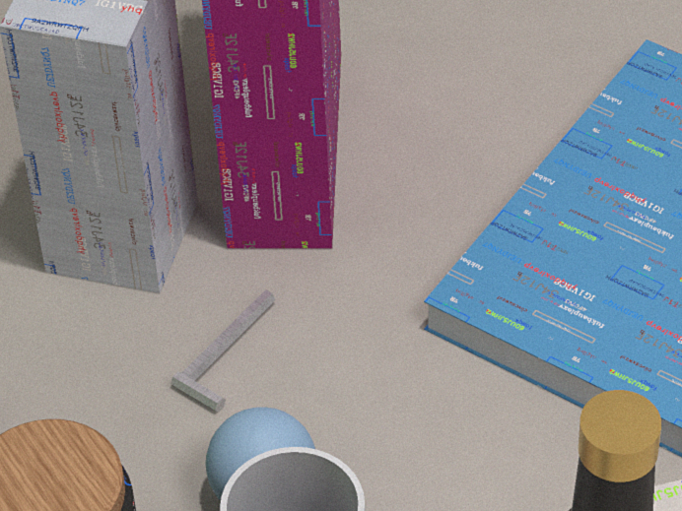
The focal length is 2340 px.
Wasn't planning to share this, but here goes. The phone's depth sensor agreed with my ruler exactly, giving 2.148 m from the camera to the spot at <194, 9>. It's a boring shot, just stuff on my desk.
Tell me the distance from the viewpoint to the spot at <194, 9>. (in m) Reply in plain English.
The distance from the camera to the spot at <194, 9> is 2.148 m.

